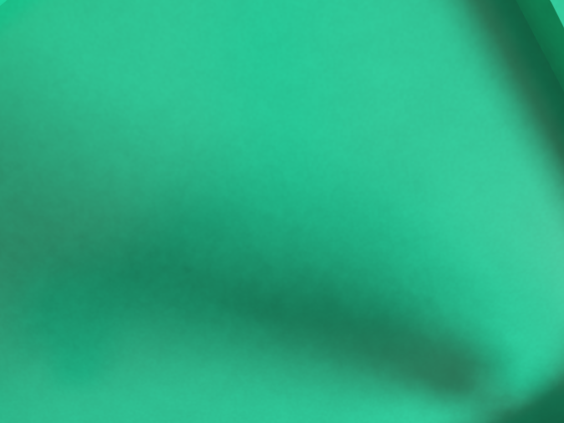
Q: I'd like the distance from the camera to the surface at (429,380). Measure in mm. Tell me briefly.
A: It's 108 mm away.
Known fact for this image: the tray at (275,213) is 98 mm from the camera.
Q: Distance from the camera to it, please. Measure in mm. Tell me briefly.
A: That's given as 98 mm.
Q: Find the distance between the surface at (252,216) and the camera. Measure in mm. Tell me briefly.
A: The depth is 98 mm.
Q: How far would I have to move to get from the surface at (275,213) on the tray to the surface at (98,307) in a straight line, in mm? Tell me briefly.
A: Straight line: 38 mm.
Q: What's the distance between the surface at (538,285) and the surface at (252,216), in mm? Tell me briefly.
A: Straight line: 55 mm.
